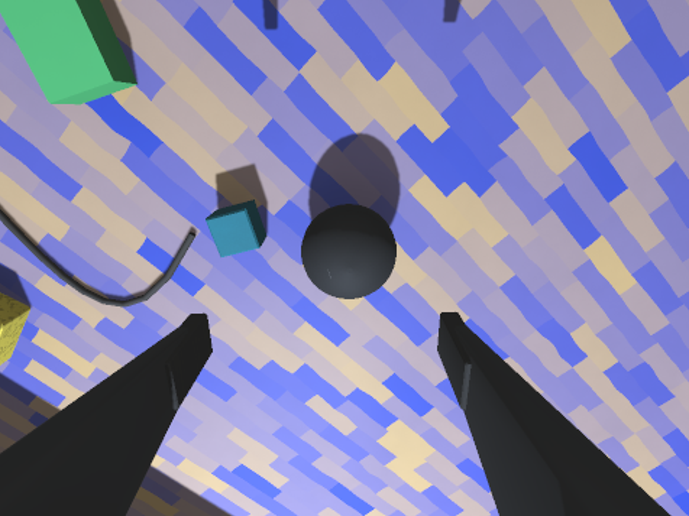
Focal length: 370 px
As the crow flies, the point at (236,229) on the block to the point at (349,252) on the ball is 83 mm.
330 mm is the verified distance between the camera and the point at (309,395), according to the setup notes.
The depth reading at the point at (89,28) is 202 mm.
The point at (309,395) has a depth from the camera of 330 mm.
